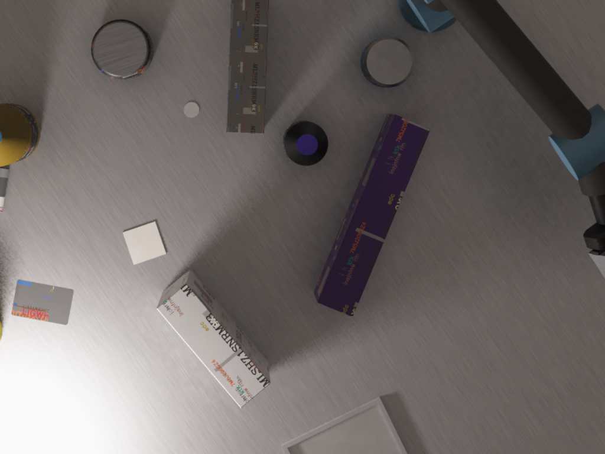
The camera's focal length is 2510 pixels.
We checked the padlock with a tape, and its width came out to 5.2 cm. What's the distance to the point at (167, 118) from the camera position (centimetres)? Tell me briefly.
Roughly 376 cm.
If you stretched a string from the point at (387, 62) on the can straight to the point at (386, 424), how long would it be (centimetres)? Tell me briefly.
I'd say 55 cm.
